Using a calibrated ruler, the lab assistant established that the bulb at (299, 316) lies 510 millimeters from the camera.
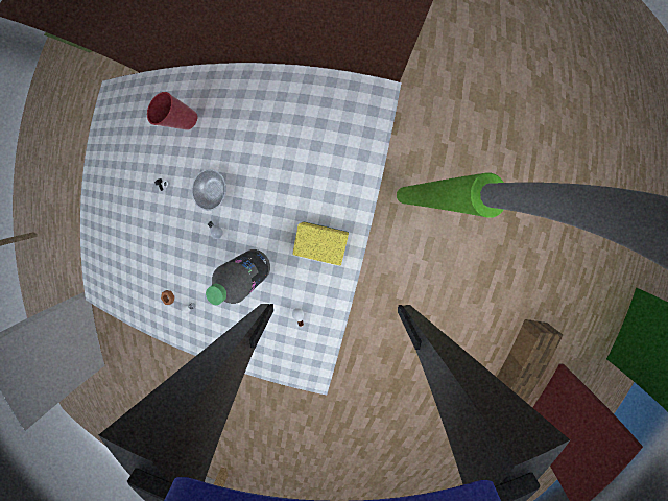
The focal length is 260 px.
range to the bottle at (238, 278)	387 millimeters.
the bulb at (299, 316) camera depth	510 millimeters.
